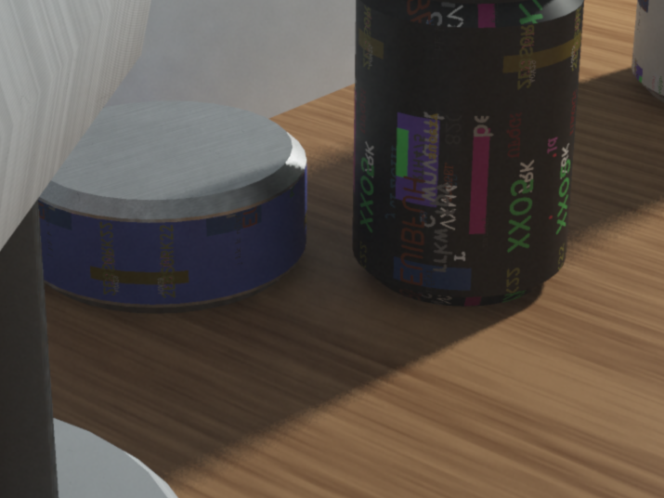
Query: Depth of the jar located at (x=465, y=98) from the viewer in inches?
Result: Roughly 18 in from the viewpoint.
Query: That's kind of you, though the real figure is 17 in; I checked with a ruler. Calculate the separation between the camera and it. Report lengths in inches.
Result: It's 17 in away.
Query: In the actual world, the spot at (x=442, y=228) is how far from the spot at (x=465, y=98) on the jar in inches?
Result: I get 1.4 in.
